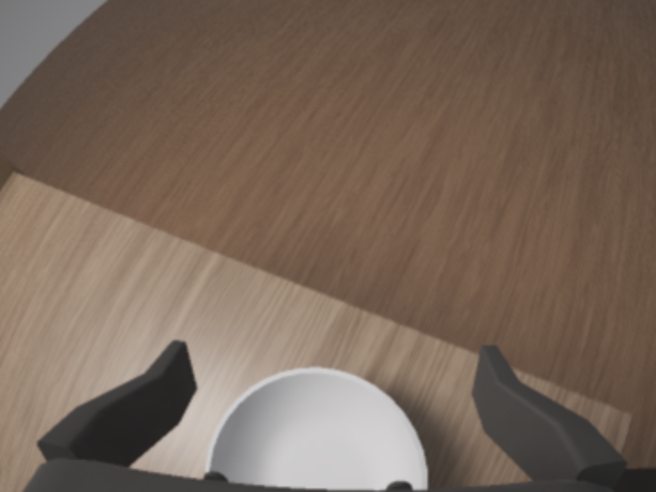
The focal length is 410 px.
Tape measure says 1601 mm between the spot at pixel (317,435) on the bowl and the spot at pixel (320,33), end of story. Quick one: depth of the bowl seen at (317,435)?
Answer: 184 mm.
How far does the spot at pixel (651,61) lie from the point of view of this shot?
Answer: 1055 mm.
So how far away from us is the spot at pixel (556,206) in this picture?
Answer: 862 mm.
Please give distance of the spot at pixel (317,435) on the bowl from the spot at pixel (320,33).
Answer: That's given as 1601 mm.
